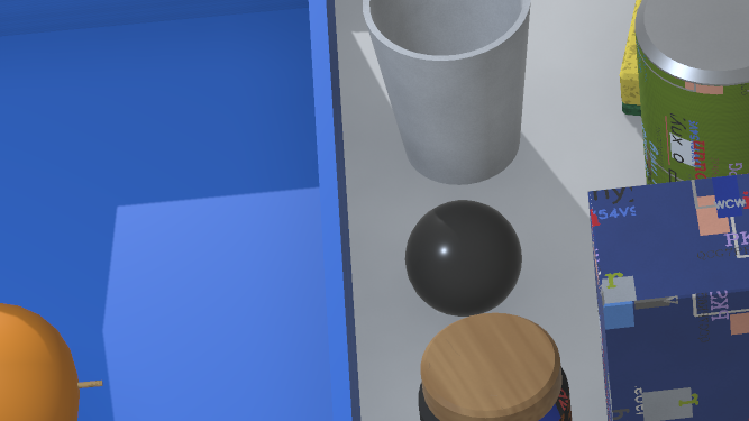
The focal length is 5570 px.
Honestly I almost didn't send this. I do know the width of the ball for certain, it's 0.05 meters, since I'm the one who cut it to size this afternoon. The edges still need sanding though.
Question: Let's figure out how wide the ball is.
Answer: Based on your figure, 0.05 meters.

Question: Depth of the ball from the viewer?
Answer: That's 2.4 meters.

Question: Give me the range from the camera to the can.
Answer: The depth is 2.38 meters.

